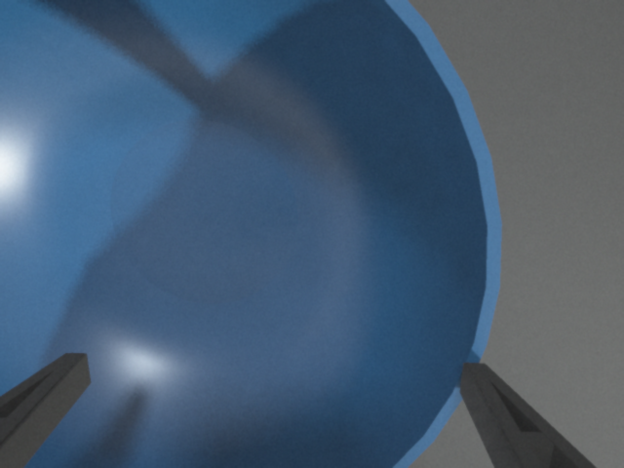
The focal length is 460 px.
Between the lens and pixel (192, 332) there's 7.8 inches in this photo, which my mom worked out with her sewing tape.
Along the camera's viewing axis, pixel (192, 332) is 7.8 inches out.
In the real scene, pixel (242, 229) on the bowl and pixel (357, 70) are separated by 3.1 inches, point to point.
